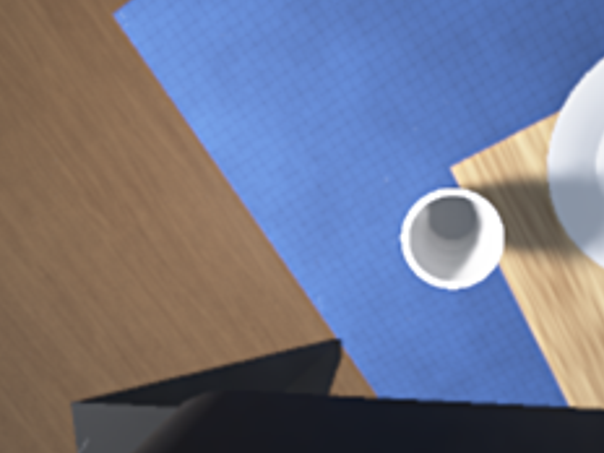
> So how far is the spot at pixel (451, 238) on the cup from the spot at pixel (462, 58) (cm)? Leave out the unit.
14.9
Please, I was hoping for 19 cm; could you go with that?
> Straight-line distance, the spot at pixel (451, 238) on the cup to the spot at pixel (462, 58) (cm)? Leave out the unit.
14.9
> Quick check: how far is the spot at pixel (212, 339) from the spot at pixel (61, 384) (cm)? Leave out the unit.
49.3
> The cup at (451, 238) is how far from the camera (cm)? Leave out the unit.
39.7
